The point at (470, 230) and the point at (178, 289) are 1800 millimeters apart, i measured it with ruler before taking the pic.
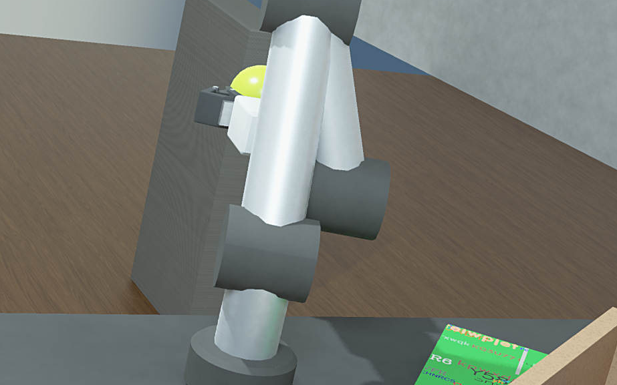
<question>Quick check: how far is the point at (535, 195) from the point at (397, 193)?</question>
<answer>711 millimeters</answer>
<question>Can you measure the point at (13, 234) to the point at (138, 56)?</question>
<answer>2511 millimeters</answer>
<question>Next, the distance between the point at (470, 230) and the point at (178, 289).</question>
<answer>1800 millimeters</answer>
